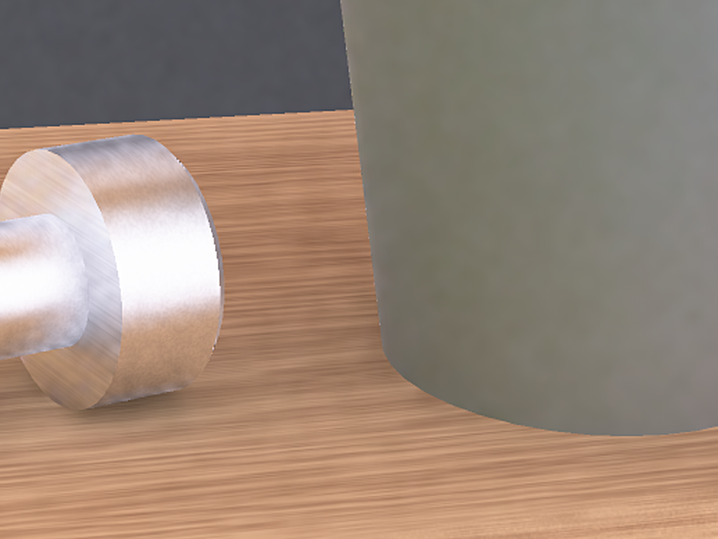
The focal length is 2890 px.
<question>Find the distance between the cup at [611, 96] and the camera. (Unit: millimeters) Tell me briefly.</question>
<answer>Looks like 392 millimeters.</answer>
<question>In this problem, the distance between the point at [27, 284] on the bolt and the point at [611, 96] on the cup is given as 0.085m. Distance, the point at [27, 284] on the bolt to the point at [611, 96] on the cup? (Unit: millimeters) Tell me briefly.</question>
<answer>Straight line: 85 millimeters.</answer>
